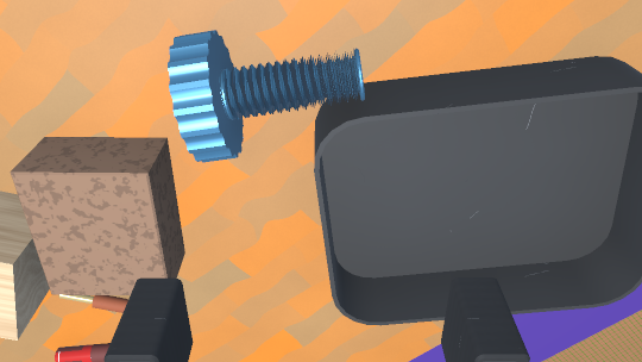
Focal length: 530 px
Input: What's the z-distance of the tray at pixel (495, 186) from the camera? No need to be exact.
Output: 25 centimetres
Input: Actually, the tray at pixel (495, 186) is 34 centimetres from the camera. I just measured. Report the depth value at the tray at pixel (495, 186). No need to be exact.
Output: 34 centimetres
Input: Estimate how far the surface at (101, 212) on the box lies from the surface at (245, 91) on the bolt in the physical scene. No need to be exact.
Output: 11 centimetres
